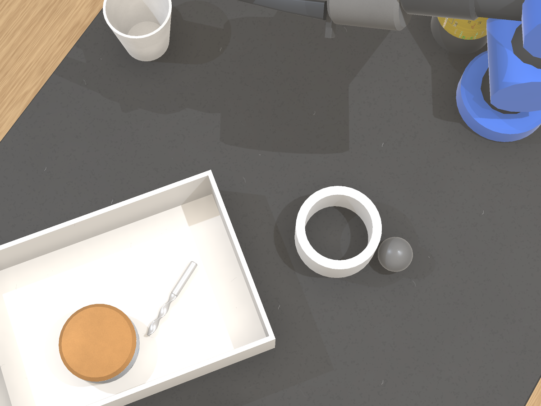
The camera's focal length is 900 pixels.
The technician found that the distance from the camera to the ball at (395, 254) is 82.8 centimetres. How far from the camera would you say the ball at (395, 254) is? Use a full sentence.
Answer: The ball at (395, 254) is at a depth of 82.8 centimetres.
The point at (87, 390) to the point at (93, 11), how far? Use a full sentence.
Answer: The straight-line distance between the point at (87, 390) and the point at (93, 11) is 100.5 centimetres.
